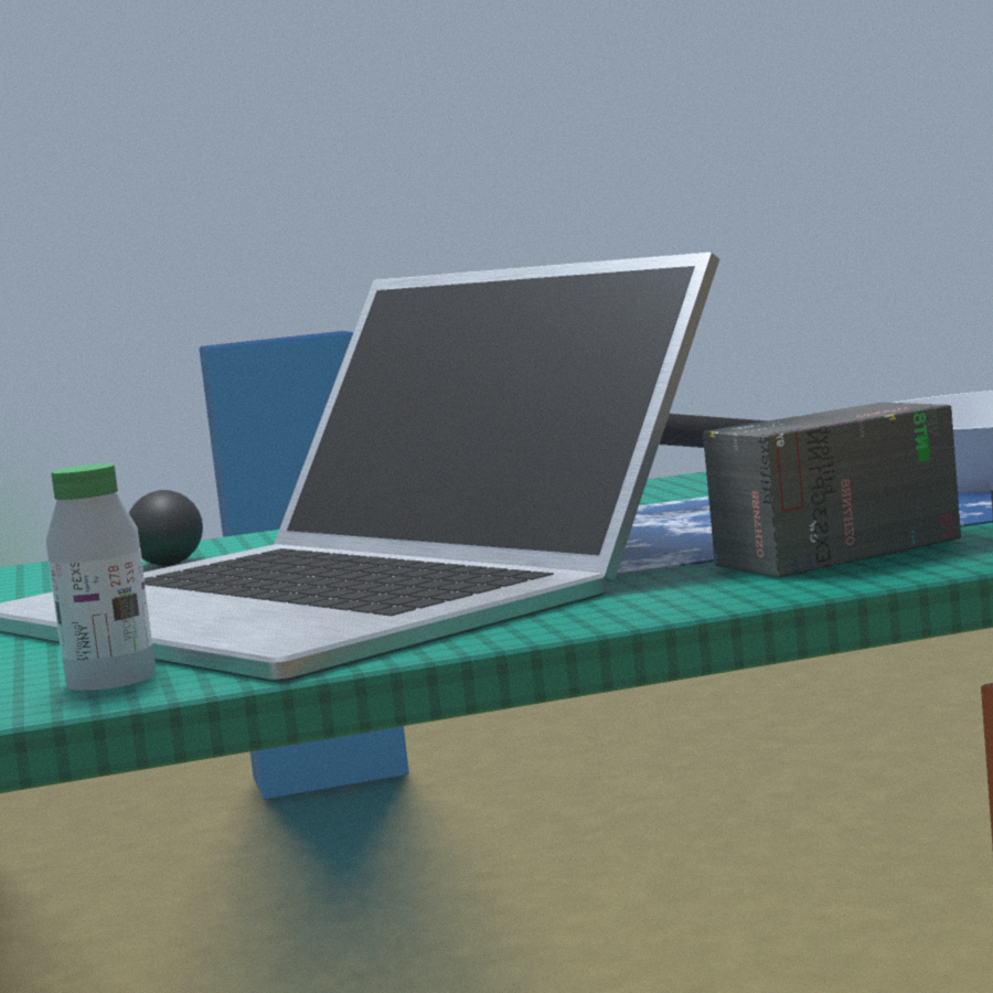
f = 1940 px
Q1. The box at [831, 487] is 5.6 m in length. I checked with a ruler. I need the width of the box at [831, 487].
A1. 3.4 inches

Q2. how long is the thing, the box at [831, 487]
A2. It looks closer to 5.6 inches, so I'd double-check that 5.6 m.

